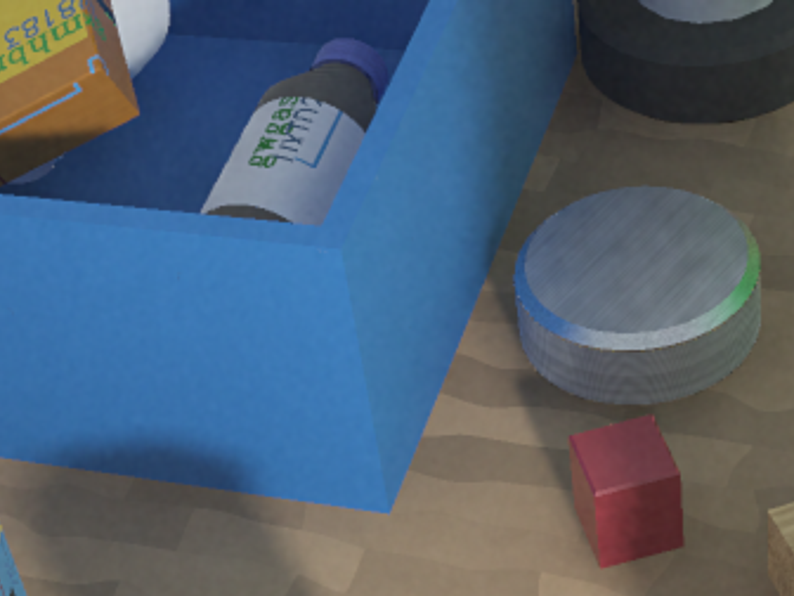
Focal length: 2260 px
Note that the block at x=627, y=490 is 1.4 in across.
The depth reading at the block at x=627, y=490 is 28.3 in.
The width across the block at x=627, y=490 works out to 1.4 in.
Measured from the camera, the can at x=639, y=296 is 30.5 in away.
